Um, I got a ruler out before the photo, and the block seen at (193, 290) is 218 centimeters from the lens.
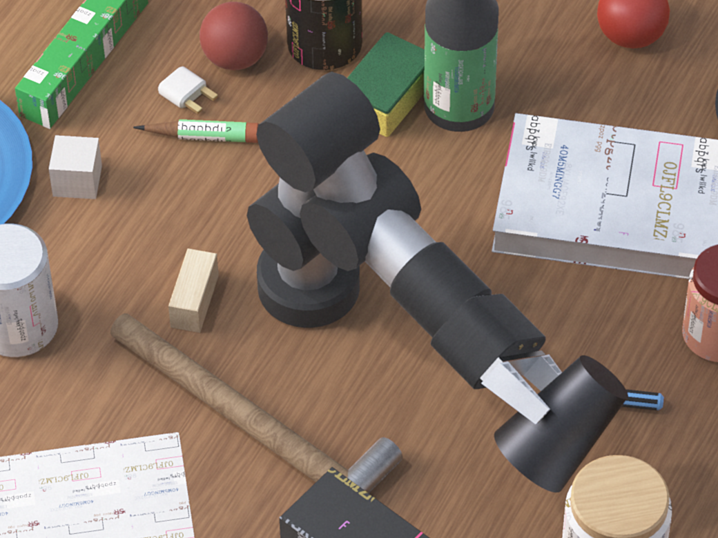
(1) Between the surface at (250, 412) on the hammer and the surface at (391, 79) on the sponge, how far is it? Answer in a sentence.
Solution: From the surface at (391, 79) on the sponge to the surface at (250, 412) on the hammer it is 33 centimeters.
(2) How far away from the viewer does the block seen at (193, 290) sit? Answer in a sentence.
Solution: Seen from the camera, the block seen at (193, 290) lies at a depth of 218 centimeters.
